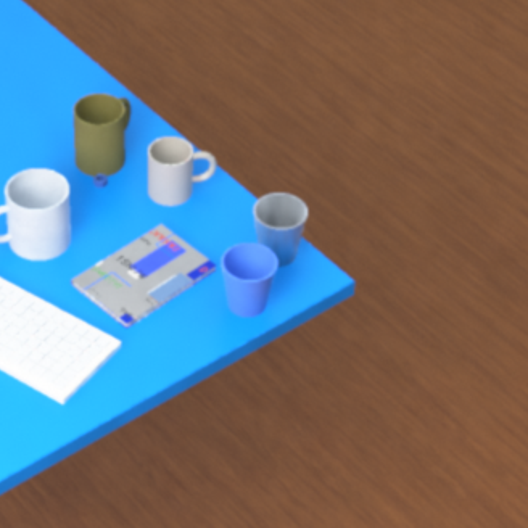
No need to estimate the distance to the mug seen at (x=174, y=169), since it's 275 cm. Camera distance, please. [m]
2.75 m
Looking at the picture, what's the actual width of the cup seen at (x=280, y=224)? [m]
around 0.07 m
